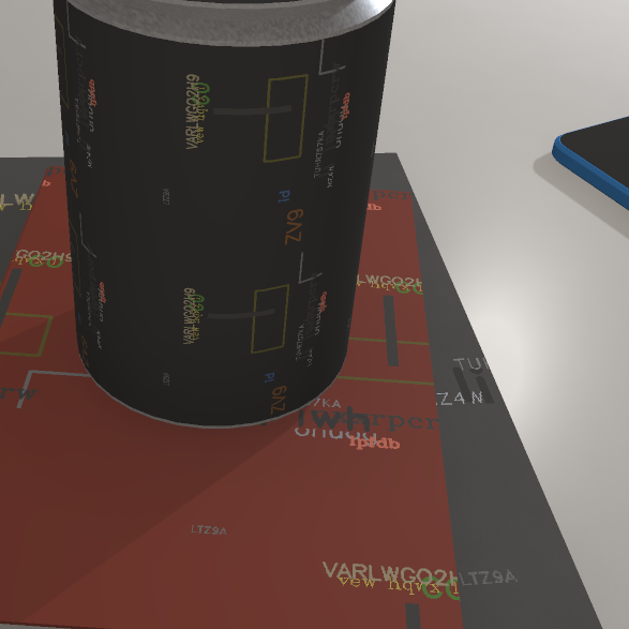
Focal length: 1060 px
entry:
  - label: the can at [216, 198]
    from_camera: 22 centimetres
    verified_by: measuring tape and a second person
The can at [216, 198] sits 22 centimetres from the camera.
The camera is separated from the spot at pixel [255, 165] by 21.6 centimetres.
